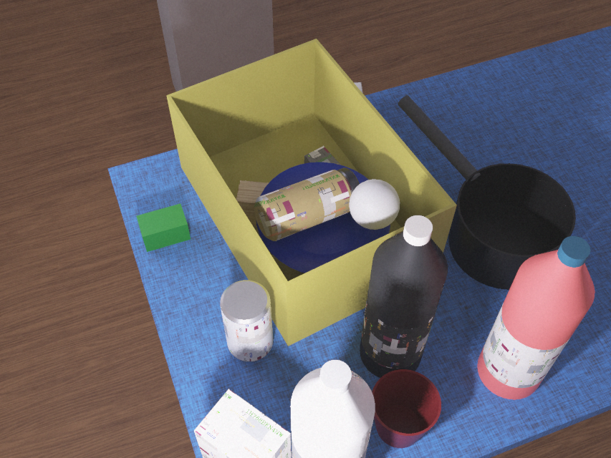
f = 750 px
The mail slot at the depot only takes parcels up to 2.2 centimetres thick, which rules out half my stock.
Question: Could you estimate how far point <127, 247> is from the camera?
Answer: 226.8 centimetres

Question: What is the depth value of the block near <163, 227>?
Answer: 114 centimetres

